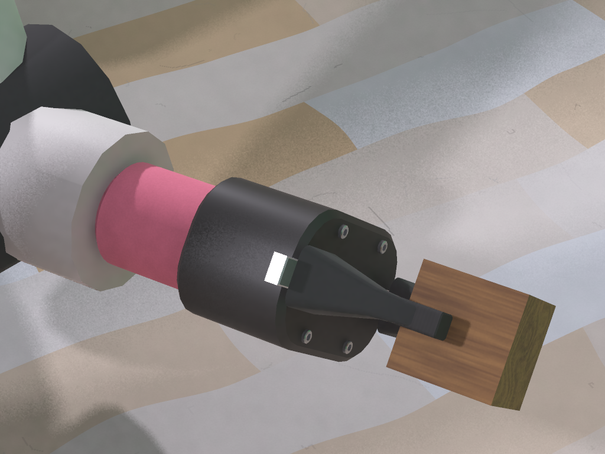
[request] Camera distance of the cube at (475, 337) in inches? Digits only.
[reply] 24
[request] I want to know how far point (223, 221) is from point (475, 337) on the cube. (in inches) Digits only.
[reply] 3.8
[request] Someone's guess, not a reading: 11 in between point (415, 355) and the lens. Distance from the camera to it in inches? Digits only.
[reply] 24.3
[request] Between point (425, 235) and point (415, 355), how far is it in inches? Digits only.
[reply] 9.2
